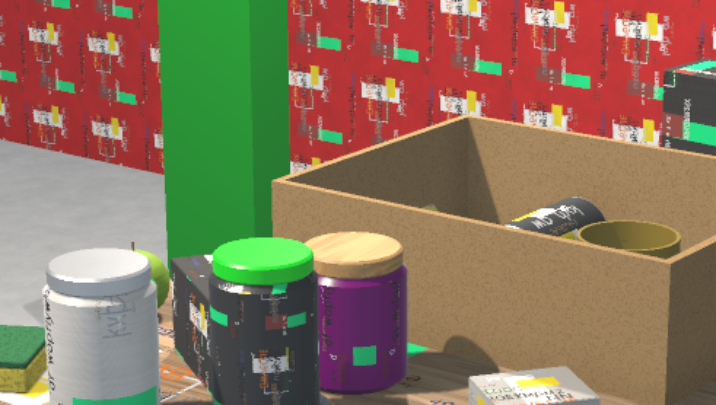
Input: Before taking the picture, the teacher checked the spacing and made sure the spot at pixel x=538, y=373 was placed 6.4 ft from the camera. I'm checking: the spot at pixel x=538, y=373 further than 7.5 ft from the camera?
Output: no
